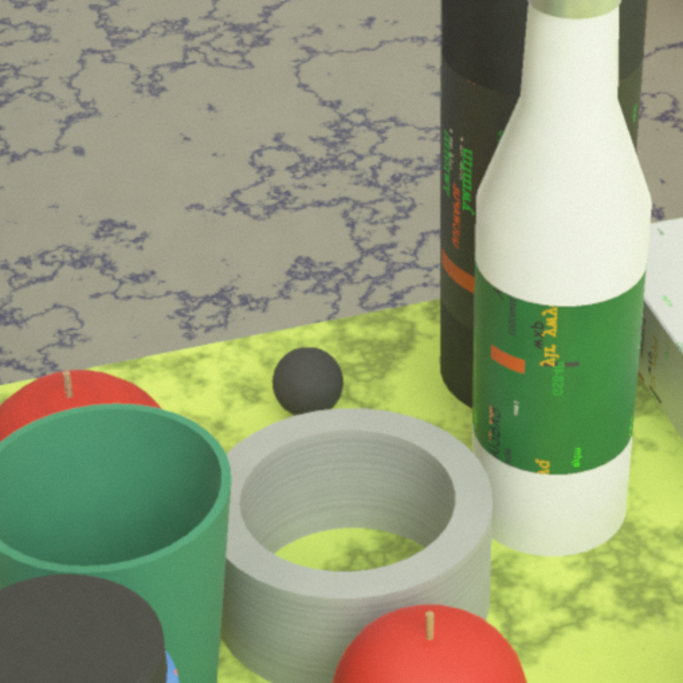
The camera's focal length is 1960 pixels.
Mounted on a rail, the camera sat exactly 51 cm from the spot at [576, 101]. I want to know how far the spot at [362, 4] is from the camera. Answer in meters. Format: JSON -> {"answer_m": 2.344}
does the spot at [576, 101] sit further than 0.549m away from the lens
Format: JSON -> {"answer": false}
